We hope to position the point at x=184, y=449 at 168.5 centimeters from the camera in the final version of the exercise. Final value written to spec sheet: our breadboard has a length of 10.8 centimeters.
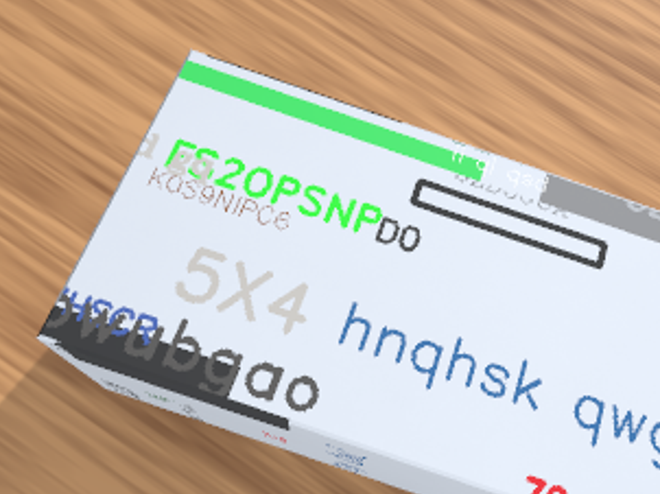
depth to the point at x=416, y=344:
18.9 centimeters
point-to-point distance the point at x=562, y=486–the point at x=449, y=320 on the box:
4.2 centimeters
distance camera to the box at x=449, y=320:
19.1 centimeters
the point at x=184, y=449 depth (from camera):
24.8 centimeters
